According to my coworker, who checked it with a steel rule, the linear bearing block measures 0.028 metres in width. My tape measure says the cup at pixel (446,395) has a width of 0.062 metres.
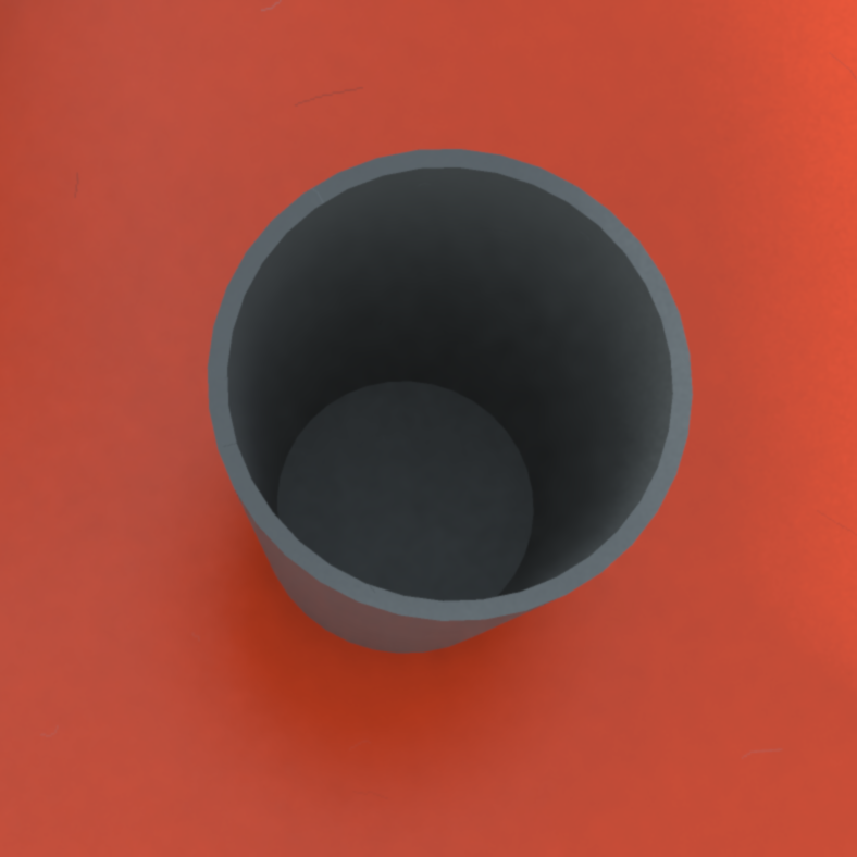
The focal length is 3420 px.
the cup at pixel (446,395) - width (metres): 0.062
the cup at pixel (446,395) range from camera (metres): 0.518
